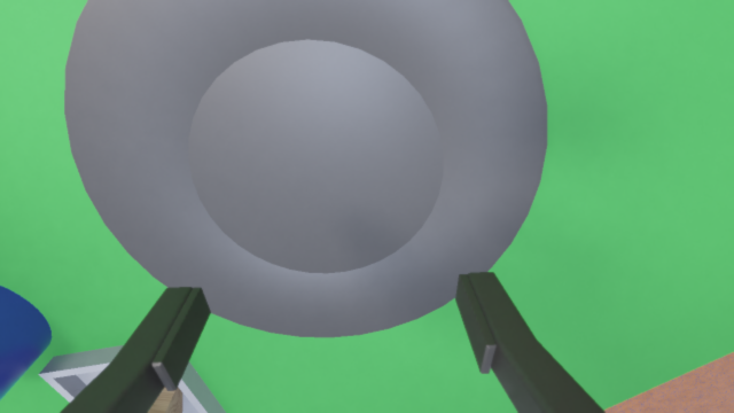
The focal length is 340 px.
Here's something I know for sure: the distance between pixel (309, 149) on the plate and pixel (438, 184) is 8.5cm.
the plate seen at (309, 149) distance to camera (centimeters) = 20.6
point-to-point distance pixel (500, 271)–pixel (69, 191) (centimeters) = 30.5
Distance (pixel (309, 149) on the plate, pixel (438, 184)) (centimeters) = 8.5
